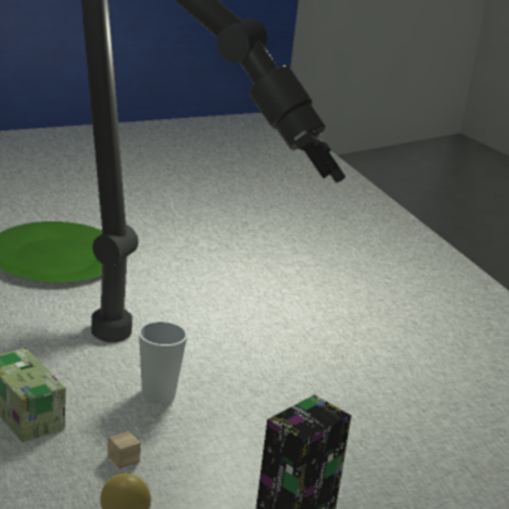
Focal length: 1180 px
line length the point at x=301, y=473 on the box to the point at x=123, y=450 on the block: 0.3 meters
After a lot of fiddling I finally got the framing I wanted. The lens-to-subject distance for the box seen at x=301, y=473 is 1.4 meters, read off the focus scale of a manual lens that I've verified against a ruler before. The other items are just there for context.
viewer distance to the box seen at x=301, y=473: 1.4 meters
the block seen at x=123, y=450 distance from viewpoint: 1.6 meters
